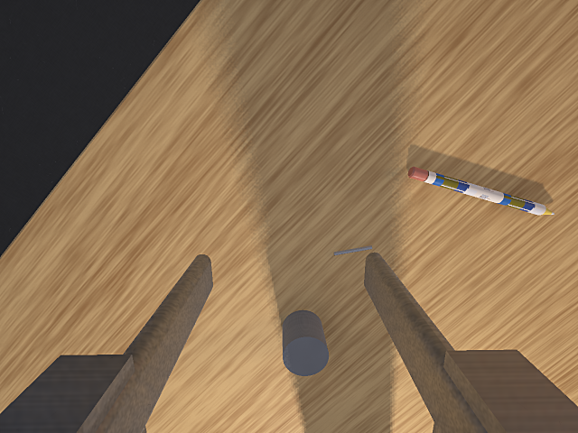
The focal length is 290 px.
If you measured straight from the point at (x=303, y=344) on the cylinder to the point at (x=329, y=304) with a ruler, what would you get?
Approx. 4.4 centimeters
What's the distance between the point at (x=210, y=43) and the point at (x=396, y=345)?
Approx. 20.6 centimeters
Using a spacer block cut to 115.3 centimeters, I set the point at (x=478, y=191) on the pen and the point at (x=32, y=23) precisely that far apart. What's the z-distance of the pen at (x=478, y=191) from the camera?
Approx. 21.4 centimeters
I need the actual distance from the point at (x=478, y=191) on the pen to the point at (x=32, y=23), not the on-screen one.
115.3 centimeters
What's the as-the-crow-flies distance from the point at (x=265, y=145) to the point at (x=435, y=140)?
Approx. 12.6 centimeters
